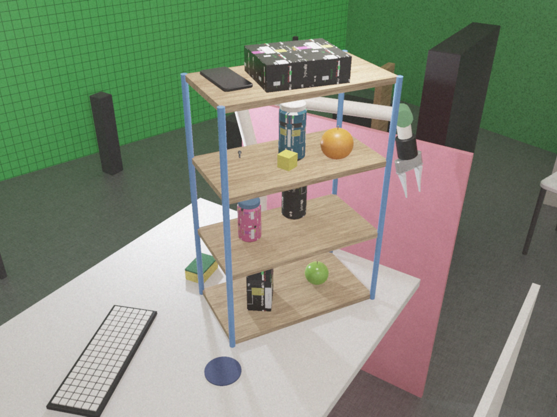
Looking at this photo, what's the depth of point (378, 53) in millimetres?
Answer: 5340 mm
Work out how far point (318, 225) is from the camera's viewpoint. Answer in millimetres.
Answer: 1532 mm
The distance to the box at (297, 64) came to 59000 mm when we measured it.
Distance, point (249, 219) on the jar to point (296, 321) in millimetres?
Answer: 324 mm
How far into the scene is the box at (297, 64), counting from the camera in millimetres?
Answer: Roughly 1176 mm. The 59000 mm figure must have the wrong number or unit.
